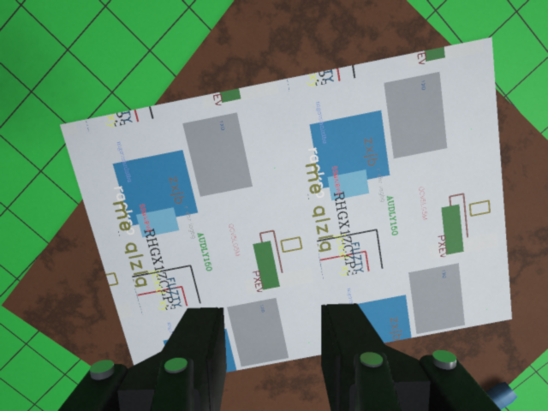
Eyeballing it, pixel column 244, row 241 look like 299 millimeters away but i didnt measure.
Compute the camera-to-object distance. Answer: 305 millimeters.
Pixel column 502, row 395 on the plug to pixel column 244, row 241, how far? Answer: 235 millimeters.
